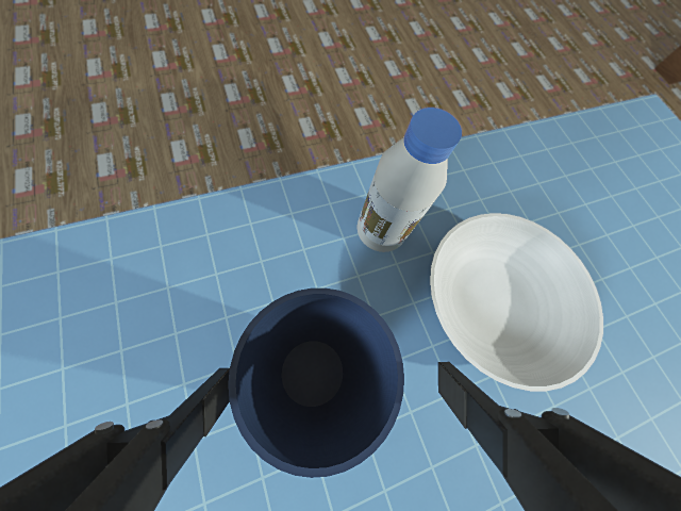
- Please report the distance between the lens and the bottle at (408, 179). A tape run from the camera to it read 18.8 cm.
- 18.8 cm
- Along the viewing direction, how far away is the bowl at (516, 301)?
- Approx. 27.3 cm
